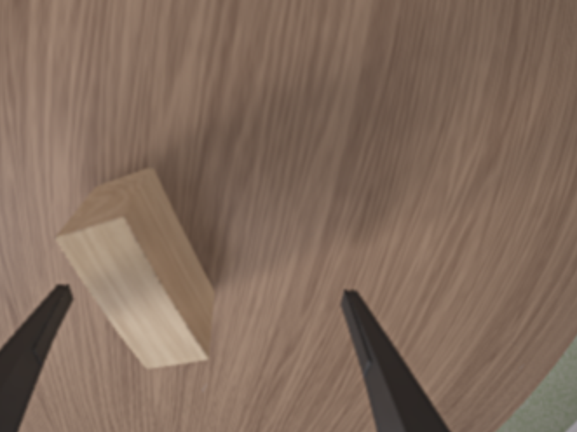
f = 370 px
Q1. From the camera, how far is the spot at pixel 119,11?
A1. 0.092 m

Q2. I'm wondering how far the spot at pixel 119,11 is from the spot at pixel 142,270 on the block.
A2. 0.079 m

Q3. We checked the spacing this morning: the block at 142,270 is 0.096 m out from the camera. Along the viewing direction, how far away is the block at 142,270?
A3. 0.096 m

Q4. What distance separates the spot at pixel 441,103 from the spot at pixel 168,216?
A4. 0.103 m

